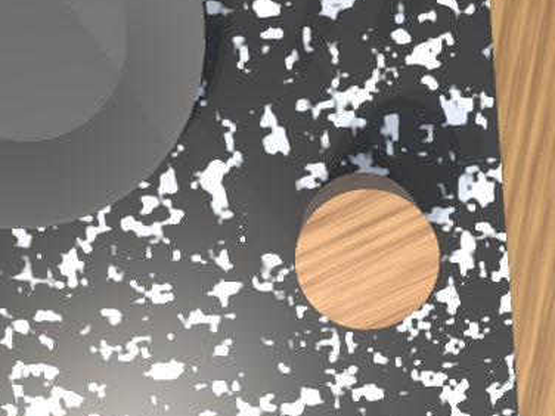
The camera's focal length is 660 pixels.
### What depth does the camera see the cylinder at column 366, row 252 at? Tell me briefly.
Depth: 9.2 inches.

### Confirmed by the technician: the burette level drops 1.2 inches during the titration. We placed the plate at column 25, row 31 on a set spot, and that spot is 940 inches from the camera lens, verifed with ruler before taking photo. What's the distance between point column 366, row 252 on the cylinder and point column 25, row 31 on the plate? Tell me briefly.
Roughly 6.4 inches in a straight line.

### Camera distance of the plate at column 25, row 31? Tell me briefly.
It looks closer to 10.8 inches, so I'd double-check that 940 inches.

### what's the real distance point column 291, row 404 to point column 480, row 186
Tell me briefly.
5 inches or so.

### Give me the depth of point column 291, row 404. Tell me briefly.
11.7 inches, roughly.

